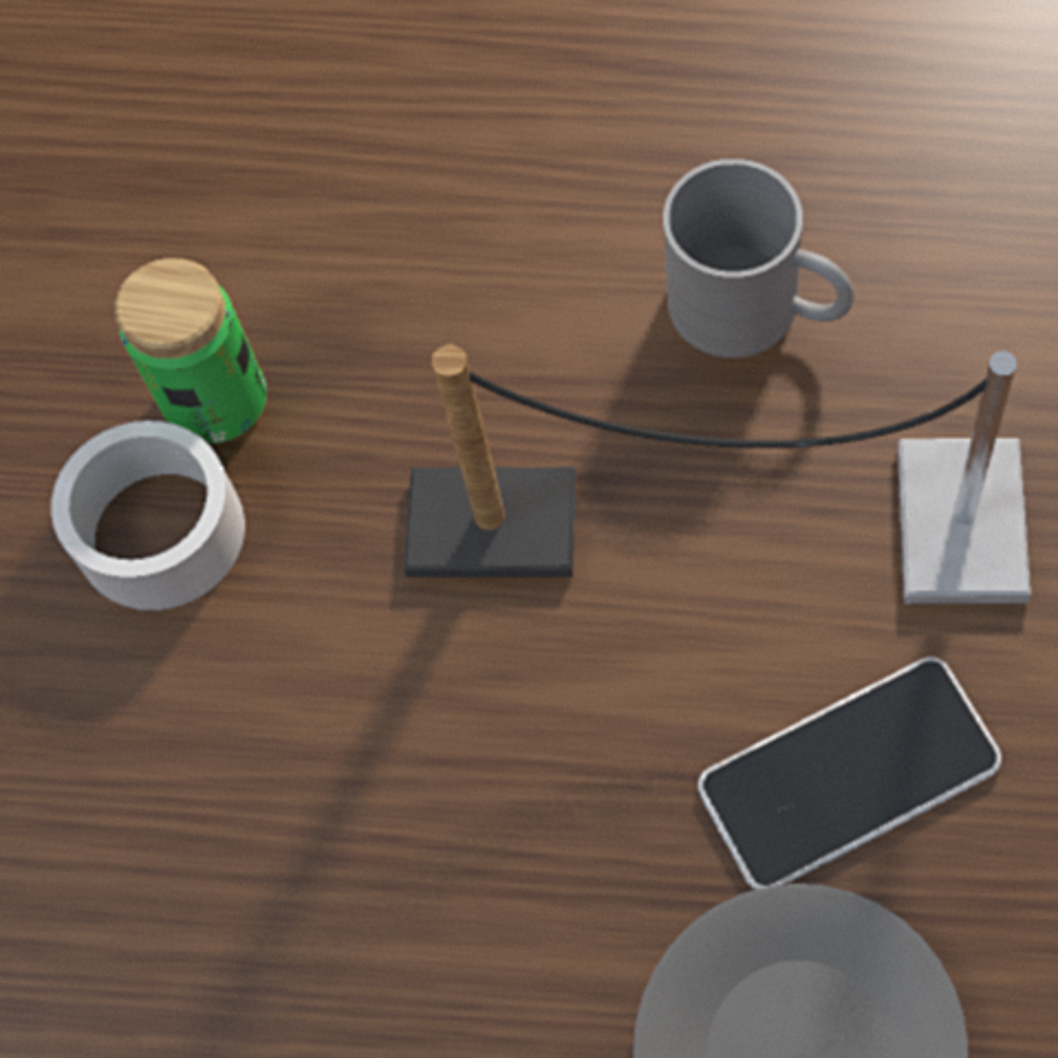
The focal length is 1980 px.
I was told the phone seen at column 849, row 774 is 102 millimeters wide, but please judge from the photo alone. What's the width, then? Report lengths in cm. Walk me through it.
Distance from the camera ≈ 107.1 cm
Endpoints: (818, 713), (881, 832)
Size in the image = √((881 − 818)² + (832 − 713)²) = 135 px
True size = distance from the camera × size in the image / focal length = 107.1 × 135 / 1980 = 7.3 cm
